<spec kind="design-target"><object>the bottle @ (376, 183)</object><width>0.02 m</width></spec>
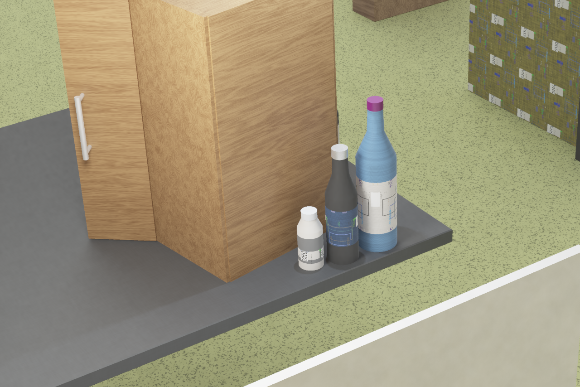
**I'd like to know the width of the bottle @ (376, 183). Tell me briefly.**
roughly 0.07 m

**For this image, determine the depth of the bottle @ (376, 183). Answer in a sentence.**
The depth is 2.31 m.

